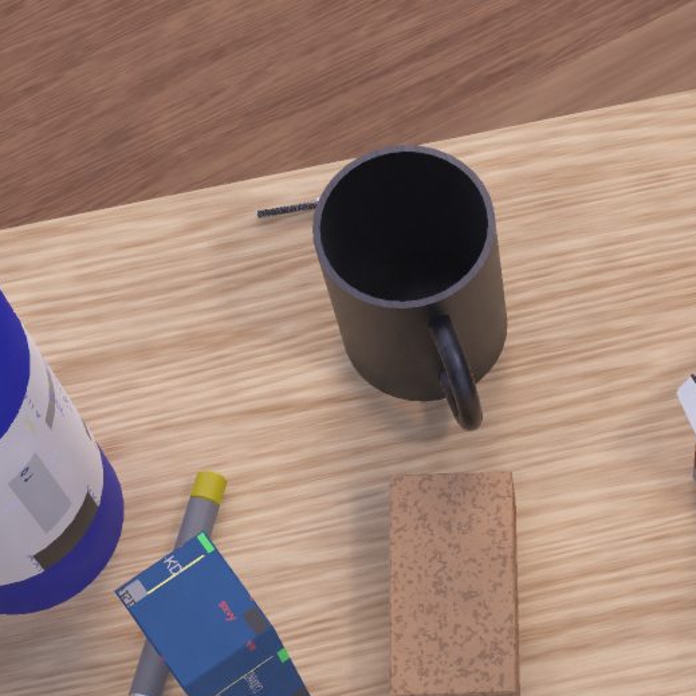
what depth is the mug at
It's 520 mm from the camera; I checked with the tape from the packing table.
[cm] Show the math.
Depth = 52.0 cm, as given
So the depth is 52.0 cm.
